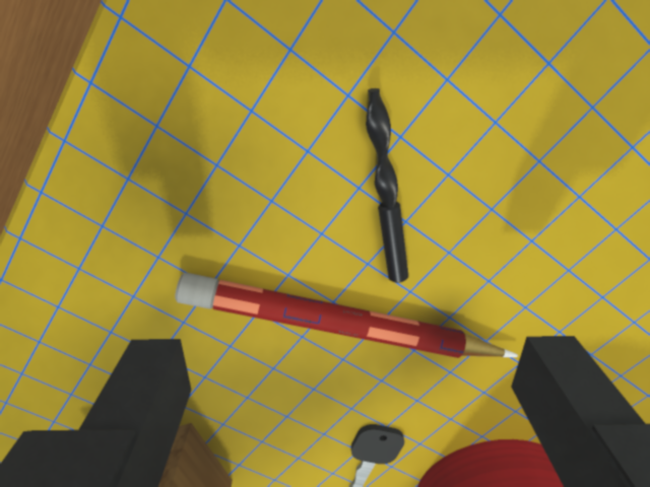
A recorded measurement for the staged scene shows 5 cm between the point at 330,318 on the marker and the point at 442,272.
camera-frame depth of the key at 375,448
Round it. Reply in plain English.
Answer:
In camera coordinates, the key at 375,448 has a depth of 21 cm.
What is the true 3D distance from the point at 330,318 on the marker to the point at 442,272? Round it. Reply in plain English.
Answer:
Going straight from the point at 330,318 on the marker to the point at 442,272 covers 5 cm.
